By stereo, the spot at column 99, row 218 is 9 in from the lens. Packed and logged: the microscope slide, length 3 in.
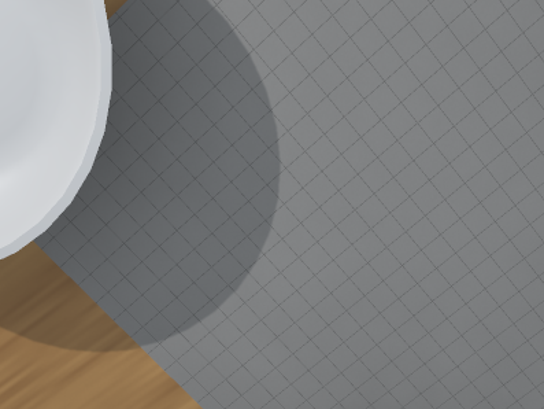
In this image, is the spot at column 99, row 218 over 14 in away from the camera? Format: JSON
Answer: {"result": false}
